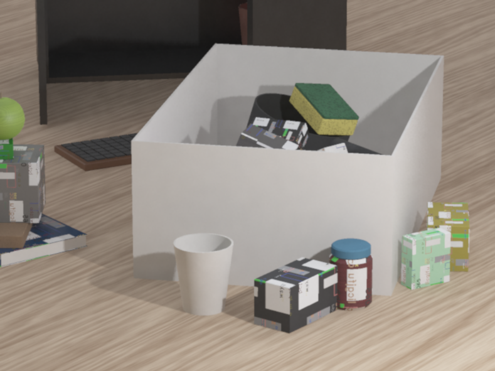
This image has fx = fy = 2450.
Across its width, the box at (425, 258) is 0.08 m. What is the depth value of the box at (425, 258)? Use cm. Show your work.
True size = 8.0 cm (from the question)
Edges: (401, 258), (449, 258)
Apparent size = 449 - 401 = 48 px
Depth = focal length * true size / apparent size = 2450 * 8.0 / 48 = 408.3 cm
